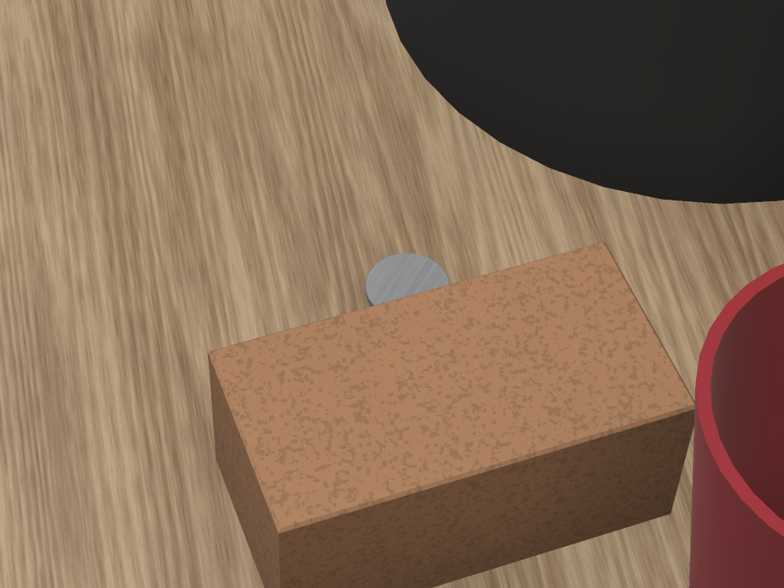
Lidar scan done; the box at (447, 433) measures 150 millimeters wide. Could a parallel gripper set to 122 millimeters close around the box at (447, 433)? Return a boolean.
false
